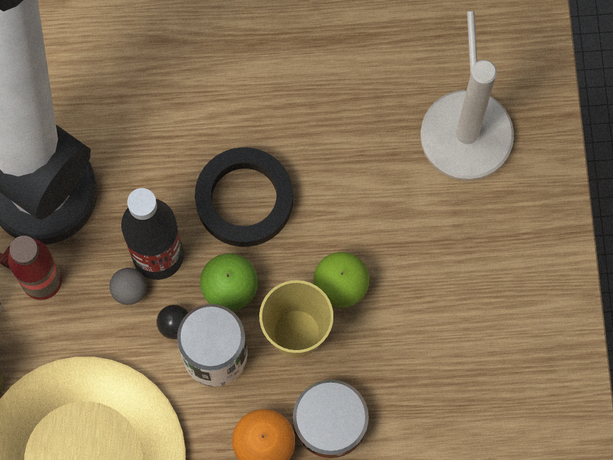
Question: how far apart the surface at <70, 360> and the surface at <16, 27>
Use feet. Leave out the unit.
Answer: 2

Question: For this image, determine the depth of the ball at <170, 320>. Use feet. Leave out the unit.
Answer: 7

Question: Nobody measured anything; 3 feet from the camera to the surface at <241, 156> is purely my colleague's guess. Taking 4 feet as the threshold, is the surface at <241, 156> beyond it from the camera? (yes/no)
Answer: yes

